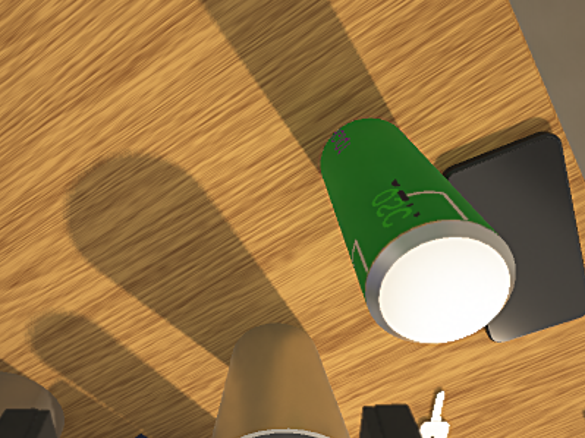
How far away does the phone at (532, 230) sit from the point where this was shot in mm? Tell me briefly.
I'd estimate 316 mm.
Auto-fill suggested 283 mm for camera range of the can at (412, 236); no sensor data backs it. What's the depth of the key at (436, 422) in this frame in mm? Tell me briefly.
Roughly 400 mm from the viewpoint.
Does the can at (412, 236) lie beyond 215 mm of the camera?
No
